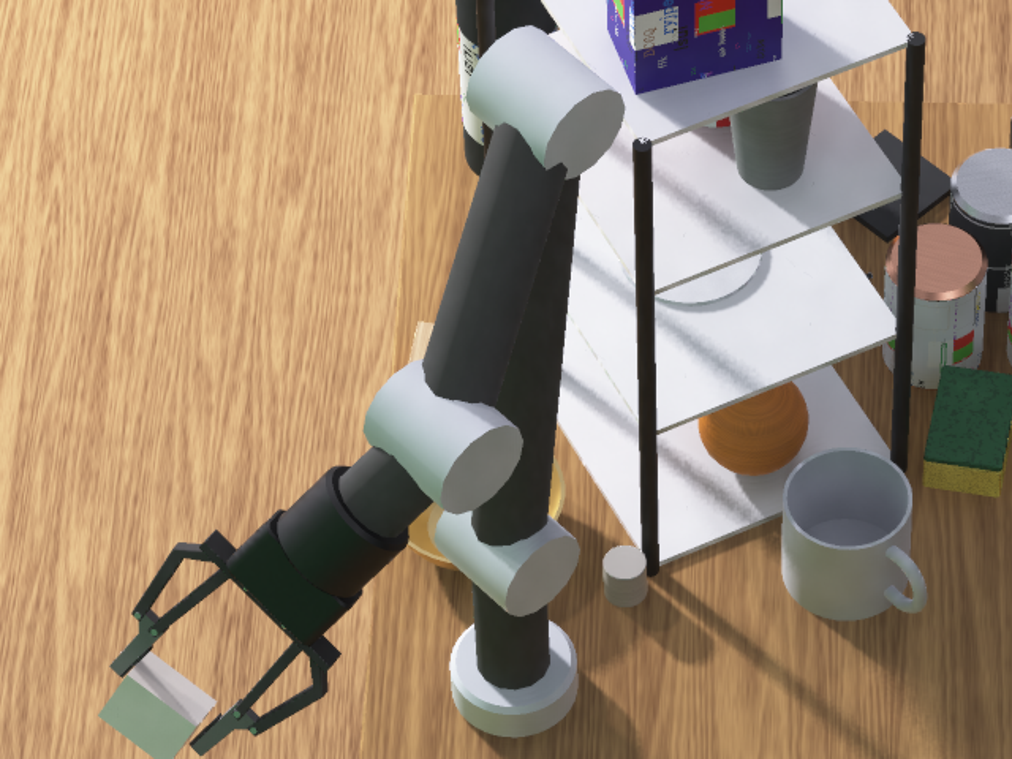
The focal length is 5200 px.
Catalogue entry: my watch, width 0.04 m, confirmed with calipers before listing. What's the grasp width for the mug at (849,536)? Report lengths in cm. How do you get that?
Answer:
Depth ≈ 365.2 cm
Endpoints: (783, 541), (910, 526)
Span in the image = √((910 - 783)² + (541 - 526)²) = 128 px
Real span = depth · span in the image / focal length = 365.2 · 128 / 5200 = 9.0 cm
